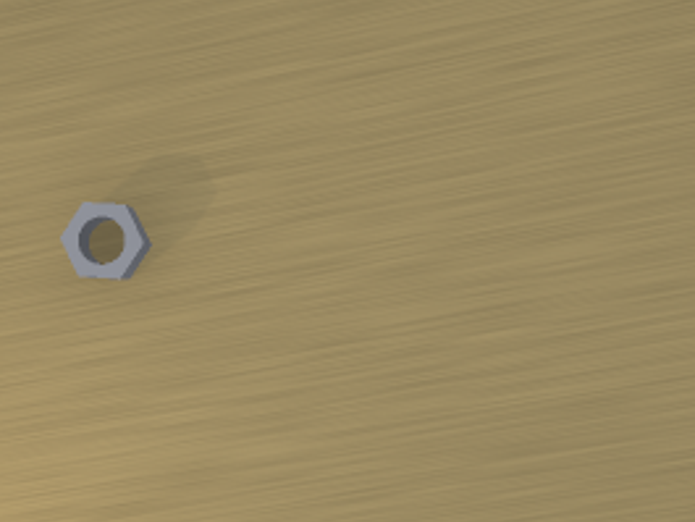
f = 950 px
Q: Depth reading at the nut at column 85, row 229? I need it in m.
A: 0.245 m
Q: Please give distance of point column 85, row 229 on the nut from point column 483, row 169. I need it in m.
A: 0.105 m
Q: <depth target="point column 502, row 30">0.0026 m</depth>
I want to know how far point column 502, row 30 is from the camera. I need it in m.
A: I think there's been a mix-up: it looks like 0.254 m, not 0.0026 m.
